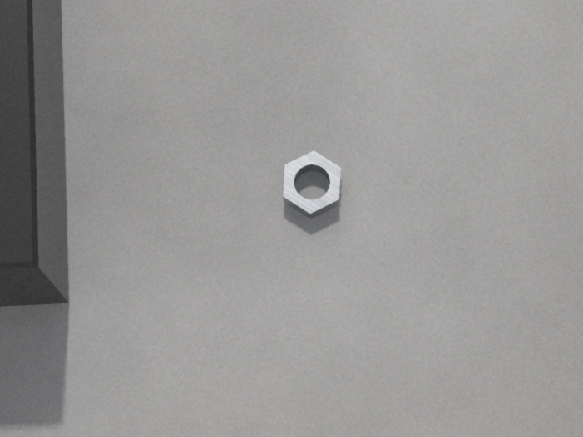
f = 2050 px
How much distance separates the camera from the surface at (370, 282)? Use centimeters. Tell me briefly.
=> Close to 47 centimetres.
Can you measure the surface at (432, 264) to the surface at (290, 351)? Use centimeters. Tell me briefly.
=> 3.8 centimetres or so.
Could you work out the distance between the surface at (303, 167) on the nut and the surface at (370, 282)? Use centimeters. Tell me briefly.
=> Roughly 3.1 centimetres in a straight line.
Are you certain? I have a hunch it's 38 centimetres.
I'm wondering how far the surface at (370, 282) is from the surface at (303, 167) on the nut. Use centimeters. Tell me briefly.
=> Around 3.1 centimetres.
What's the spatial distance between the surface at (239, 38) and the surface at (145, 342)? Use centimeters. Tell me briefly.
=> Somewhere around 7.5 centimetres.
